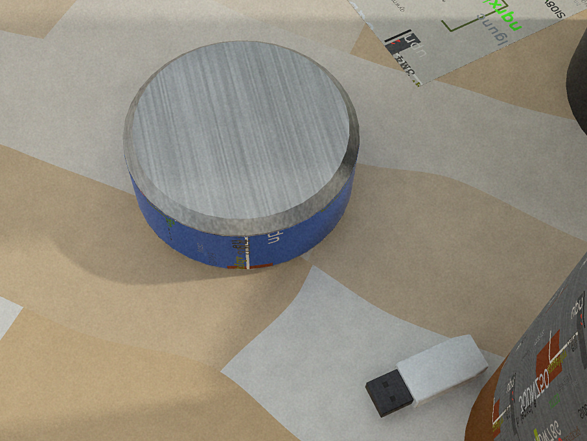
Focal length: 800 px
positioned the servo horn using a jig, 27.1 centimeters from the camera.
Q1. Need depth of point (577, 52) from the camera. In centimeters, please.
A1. 33.3

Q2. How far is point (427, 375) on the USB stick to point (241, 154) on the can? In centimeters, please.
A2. 9.9

